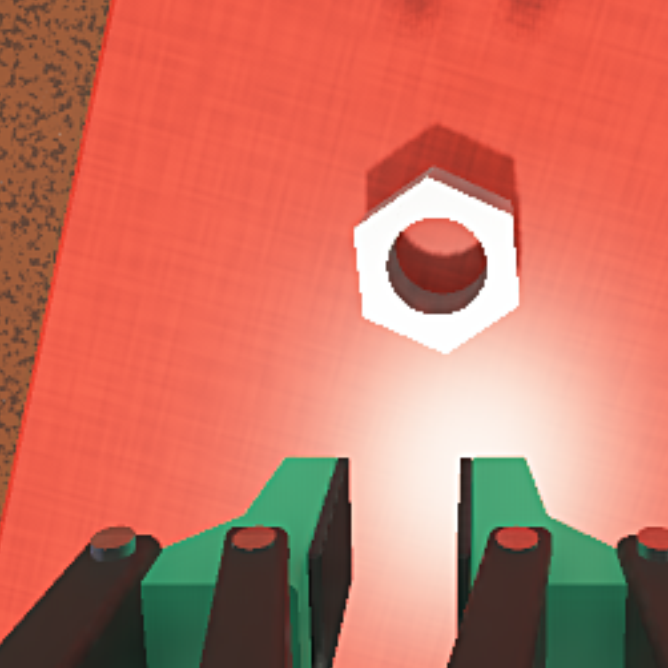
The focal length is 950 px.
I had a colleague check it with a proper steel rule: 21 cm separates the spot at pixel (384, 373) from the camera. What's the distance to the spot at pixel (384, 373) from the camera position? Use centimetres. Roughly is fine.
21 cm

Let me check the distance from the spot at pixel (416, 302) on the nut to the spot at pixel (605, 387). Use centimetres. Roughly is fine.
5 cm

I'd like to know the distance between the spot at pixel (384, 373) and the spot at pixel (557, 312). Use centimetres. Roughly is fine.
4 cm

